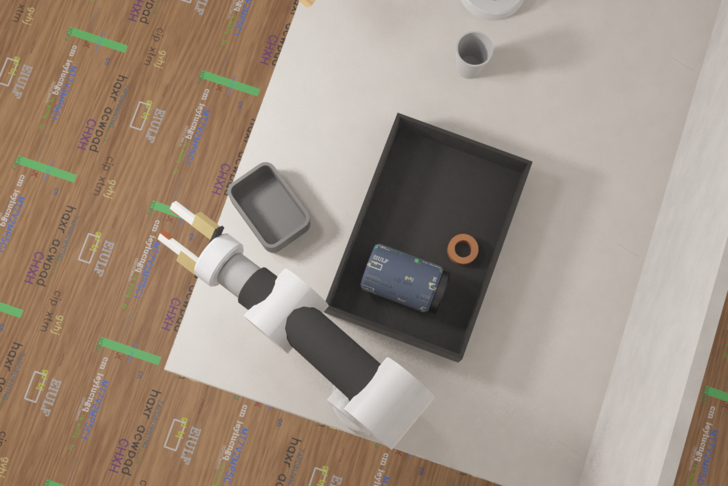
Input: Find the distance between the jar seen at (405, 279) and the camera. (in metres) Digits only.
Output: 2
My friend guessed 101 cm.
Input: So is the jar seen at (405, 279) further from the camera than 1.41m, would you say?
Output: Yes.
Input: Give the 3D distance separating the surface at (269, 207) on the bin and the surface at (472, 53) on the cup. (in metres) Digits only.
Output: 0.48
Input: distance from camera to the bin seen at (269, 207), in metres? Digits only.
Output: 2.11
